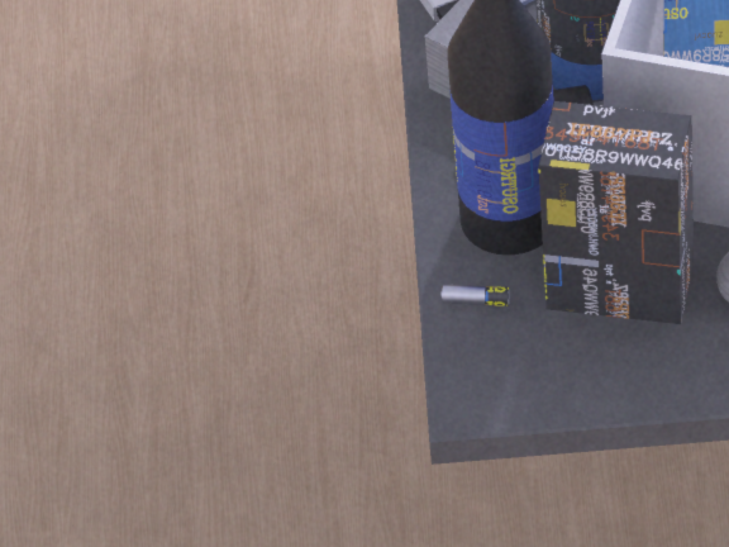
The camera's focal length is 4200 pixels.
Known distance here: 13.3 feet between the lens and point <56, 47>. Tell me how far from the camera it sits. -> 13.3 feet
